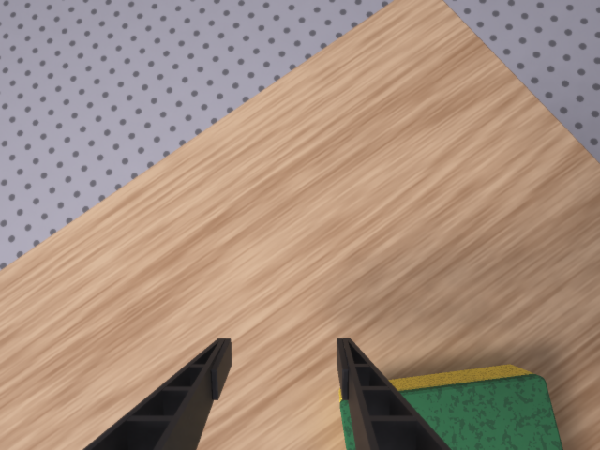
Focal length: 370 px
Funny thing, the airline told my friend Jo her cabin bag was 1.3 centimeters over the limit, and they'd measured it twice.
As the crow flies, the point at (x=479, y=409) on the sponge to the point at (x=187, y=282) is 16.9 centimeters.
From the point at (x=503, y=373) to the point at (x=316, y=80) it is 20.1 centimeters.
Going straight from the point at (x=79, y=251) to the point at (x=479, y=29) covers 116.6 centimeters.
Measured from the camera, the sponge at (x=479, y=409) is 17.1 centimeters away.
